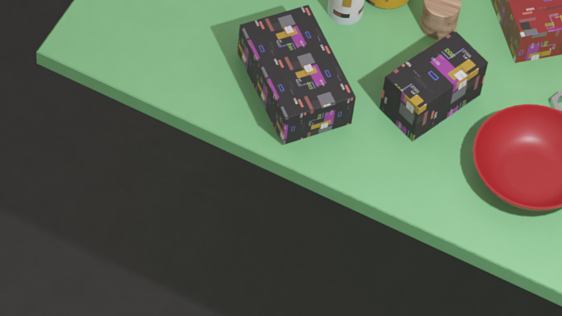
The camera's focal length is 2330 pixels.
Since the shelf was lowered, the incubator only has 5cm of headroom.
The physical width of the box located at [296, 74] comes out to 11cm.
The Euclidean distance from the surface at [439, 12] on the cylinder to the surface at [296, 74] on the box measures 23cm.
